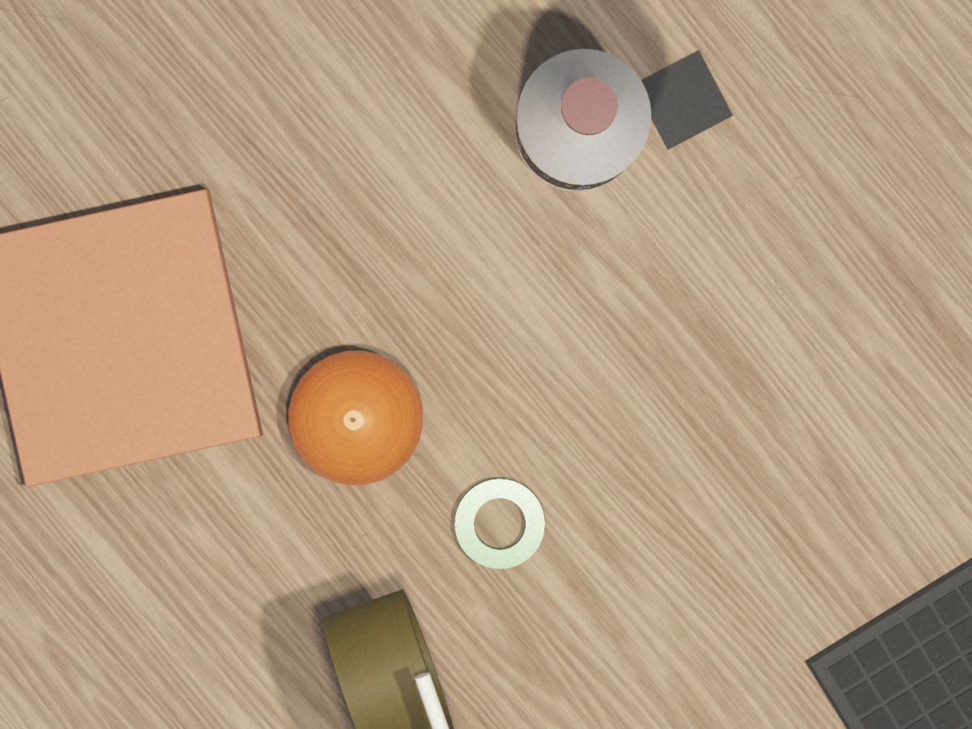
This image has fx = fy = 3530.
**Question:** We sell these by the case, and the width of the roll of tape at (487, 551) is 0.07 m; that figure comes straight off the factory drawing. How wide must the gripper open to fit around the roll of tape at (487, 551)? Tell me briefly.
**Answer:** 0.07 m wide.

